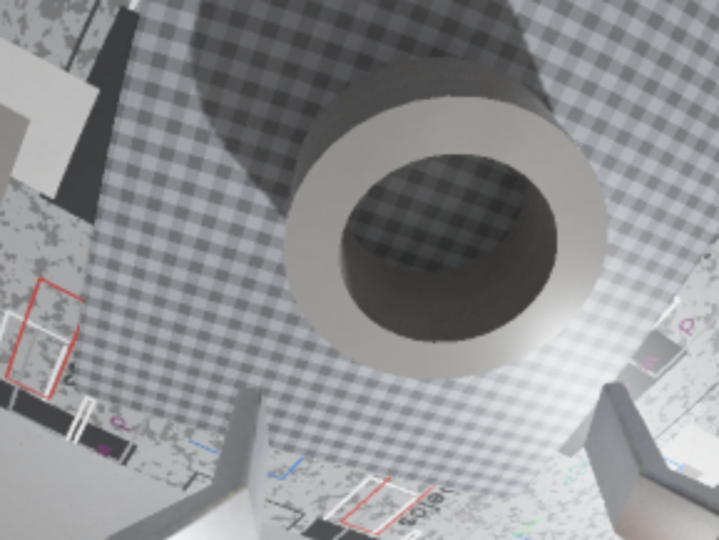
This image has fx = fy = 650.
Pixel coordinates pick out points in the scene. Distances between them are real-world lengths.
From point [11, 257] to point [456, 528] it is 0.304m.
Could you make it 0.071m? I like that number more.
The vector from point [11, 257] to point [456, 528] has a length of 0.304m.
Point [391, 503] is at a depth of 0.372m.
